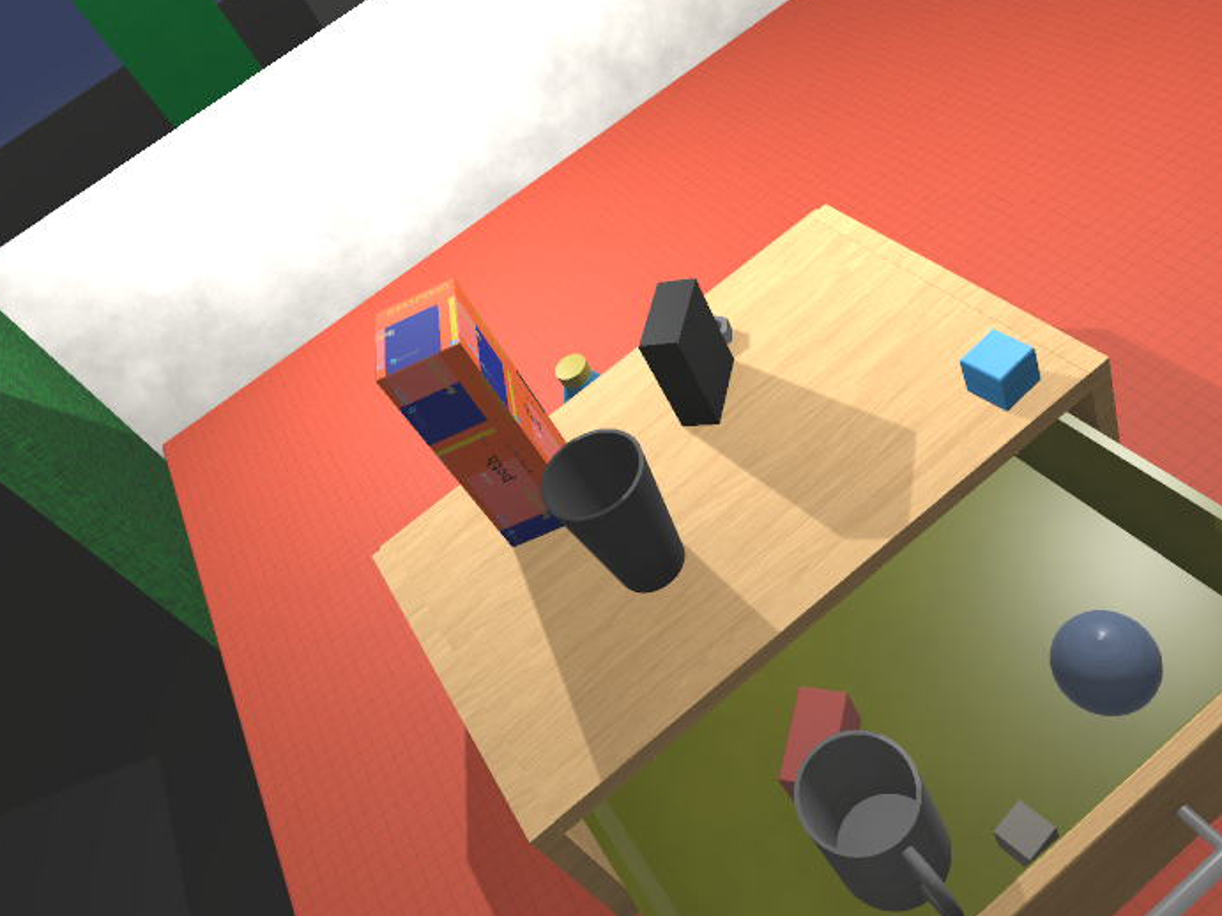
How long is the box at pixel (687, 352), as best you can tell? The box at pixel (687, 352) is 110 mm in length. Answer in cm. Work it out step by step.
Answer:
Physical size = 11.0 cm (your figure)
There's nothing to calculate: the length is 11.0 cm.
